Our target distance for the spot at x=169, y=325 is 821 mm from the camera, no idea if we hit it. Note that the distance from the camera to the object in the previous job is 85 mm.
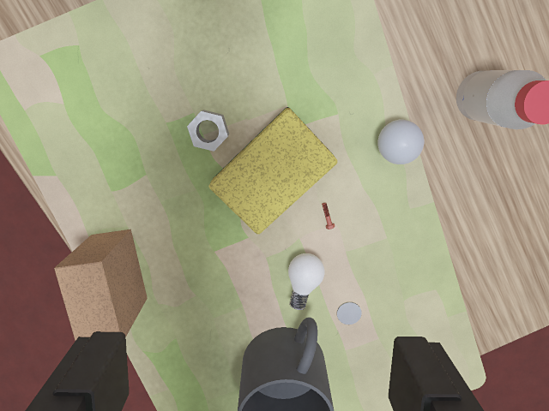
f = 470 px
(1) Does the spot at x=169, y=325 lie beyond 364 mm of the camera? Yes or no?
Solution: Yes
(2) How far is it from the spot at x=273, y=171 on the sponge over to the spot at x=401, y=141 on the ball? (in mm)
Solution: About 112 mm
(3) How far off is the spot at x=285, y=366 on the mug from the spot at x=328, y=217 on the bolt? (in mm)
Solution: About 143 mm
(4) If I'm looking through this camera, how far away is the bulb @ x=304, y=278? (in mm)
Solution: About 440 mm
